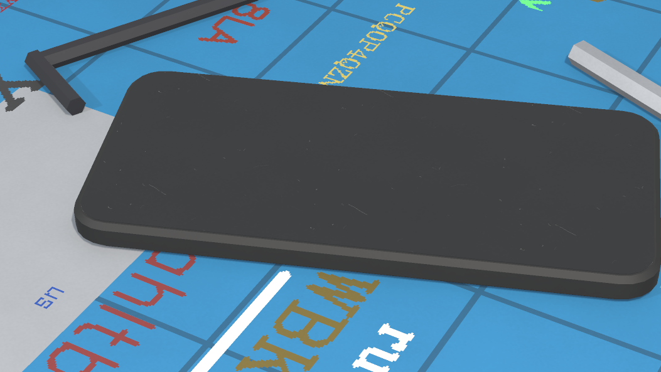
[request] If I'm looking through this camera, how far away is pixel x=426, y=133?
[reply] about 16.6 inches
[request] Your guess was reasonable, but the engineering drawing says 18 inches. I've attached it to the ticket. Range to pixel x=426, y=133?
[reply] 18 inches
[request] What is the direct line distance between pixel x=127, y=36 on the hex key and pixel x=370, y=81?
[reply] about 3.3 inches
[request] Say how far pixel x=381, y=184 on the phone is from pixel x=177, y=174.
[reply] about 2.4 inches
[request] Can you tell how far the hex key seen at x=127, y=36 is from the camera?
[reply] about 20.1 inches
